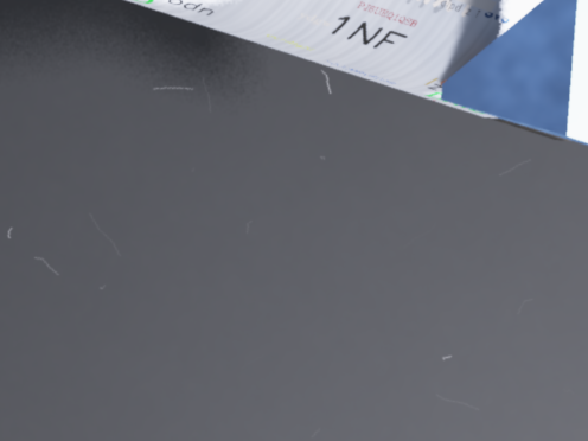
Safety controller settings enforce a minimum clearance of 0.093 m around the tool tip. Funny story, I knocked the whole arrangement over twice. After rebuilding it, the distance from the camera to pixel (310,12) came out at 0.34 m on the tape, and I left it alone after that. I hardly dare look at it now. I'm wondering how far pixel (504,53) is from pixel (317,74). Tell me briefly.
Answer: It comes to 0.26 m.
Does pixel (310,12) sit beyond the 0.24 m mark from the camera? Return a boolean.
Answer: true
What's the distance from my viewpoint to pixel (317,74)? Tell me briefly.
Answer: That's 0.6 m.
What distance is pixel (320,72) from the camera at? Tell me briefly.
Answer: That's 0.6 m.
